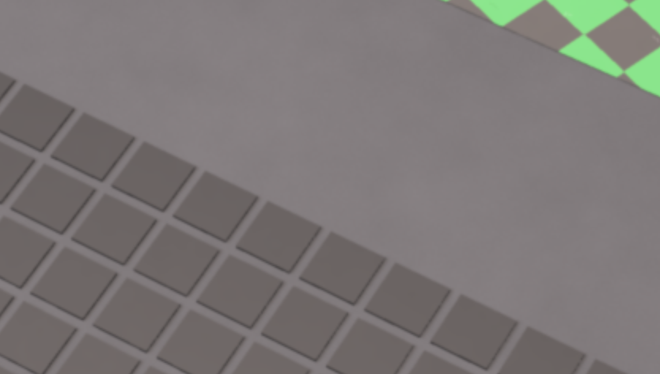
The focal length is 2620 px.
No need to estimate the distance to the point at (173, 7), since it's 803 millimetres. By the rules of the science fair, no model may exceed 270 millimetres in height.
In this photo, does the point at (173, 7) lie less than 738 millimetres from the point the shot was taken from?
no

